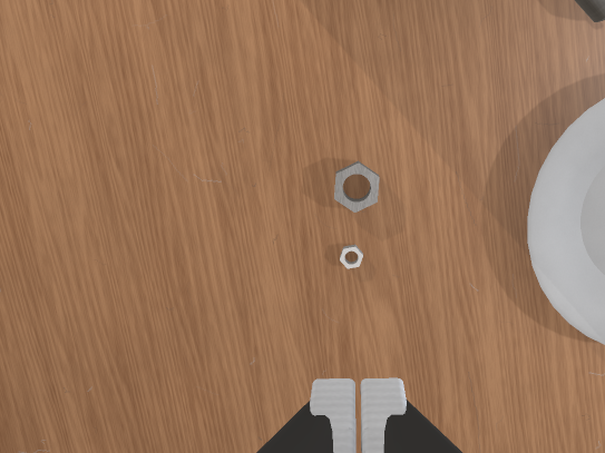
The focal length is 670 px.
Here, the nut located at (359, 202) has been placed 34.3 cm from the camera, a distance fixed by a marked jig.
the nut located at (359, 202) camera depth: 34.3 cm
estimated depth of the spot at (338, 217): 35.7 cm
